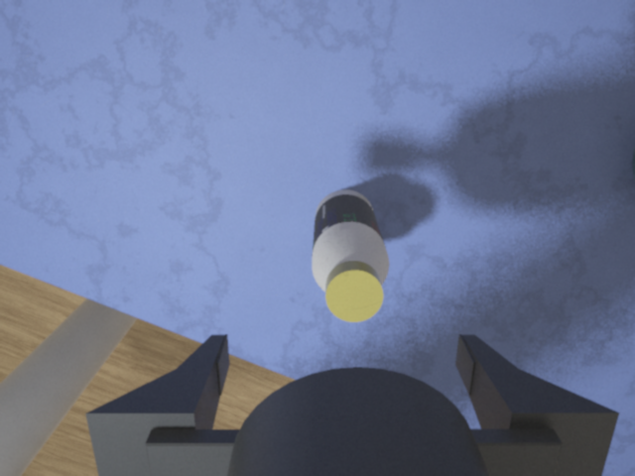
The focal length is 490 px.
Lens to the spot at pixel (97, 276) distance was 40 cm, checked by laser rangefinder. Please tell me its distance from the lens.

Along the camera's viewing axis, the spot at pixel (97, 276) is 40 cm out.

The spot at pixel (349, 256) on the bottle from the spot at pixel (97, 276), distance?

The vector from the spot at pixel (349, 256) on the bottle to the spot at pixel (97, 276) has a length of 23.8 cm.

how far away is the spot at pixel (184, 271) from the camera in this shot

The distance from the camera to the spot at pixel (184, 271) is 39.7 cm.

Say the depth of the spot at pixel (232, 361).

Relative to the camera, the spot at pixel (232, 361) sits at a depth of 130.6 cm.

